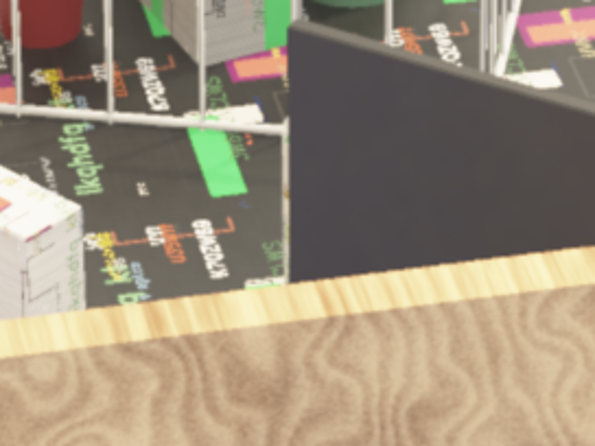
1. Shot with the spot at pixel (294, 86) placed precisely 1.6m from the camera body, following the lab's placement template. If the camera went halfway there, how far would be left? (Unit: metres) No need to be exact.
0.8
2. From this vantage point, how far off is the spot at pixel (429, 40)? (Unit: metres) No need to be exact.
2.2
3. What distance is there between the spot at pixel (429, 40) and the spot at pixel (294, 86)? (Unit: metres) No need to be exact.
0.7
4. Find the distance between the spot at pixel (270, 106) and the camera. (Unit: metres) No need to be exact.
2.2
